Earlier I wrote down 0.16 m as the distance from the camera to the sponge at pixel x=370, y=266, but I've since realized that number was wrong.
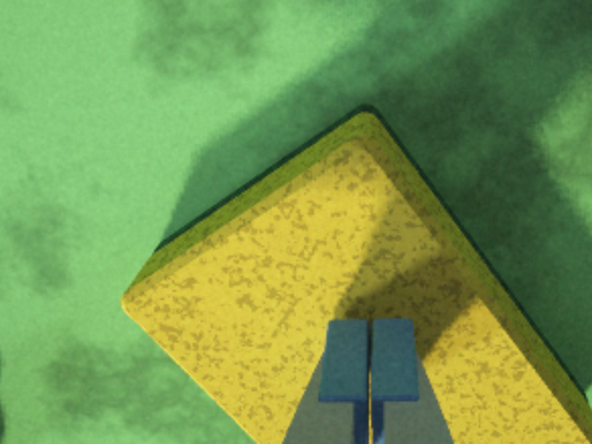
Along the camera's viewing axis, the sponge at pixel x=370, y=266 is 0.131 m out.
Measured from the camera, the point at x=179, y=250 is 0.143 m away.
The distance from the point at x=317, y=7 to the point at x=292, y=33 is 0.008 m.
